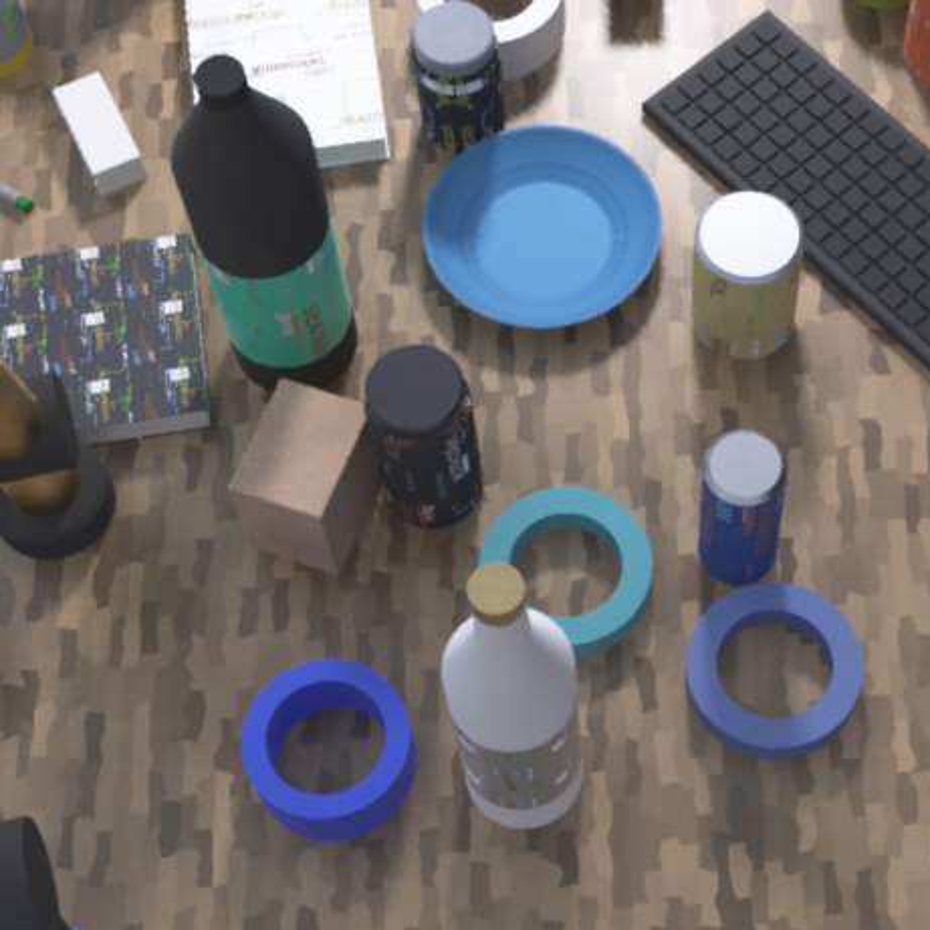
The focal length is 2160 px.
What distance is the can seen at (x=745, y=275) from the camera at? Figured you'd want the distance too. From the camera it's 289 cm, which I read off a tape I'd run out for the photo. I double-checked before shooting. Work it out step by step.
Distance: about 289.0 cm (given)
So the depth is 289.0 cm.
